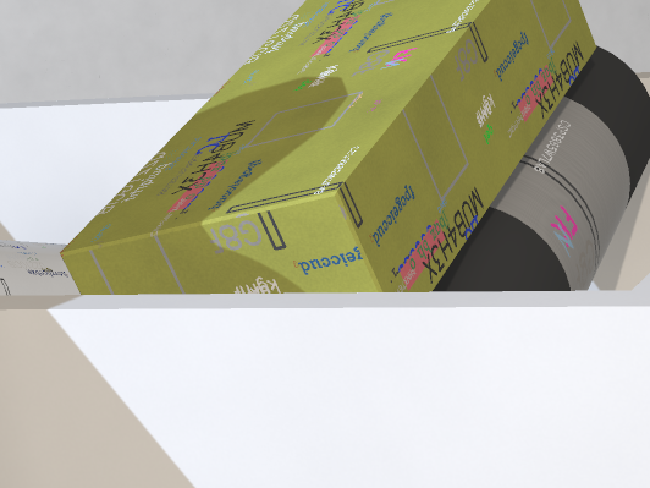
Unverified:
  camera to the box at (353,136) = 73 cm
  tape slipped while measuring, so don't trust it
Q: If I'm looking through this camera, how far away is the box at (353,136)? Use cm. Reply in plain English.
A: The box at (353,136) sits about 54.8 centimeters away.
